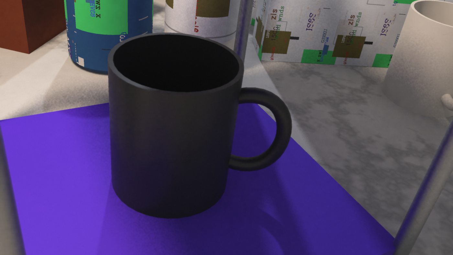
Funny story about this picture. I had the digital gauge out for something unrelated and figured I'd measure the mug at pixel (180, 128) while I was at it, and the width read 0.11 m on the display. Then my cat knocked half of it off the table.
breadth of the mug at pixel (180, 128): 0.11 m
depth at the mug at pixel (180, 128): 0.25 m
